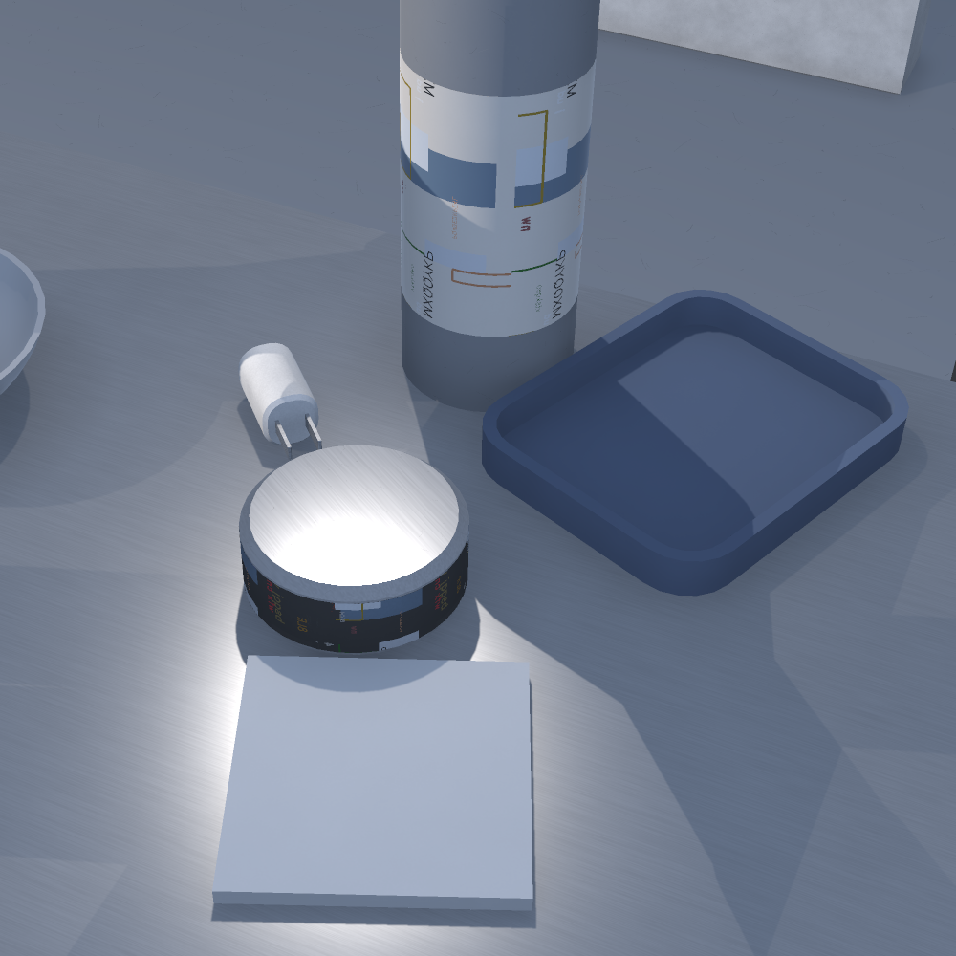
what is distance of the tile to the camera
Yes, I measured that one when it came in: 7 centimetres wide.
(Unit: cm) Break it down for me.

Real size = 7.0 cm (from the question)
Edge pixels: (229, 779), (530, 786)
Size in pixels = √((530 - 229)² + (786 - 779)²) = 301 px
Focal length ≈ 1710 px
Depth = focal length × real size / size in pixels = 1710 × 7.0 / 301 = 39.8 cm
